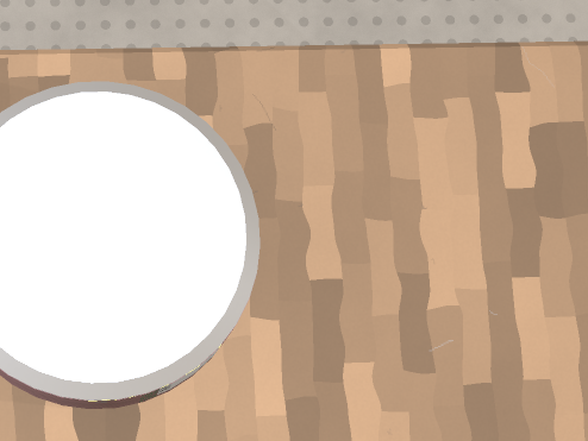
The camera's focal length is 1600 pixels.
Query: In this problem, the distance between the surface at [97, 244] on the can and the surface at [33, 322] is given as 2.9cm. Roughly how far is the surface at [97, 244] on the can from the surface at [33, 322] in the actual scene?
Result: 2.9cm.
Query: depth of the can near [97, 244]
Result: 46.1cm.
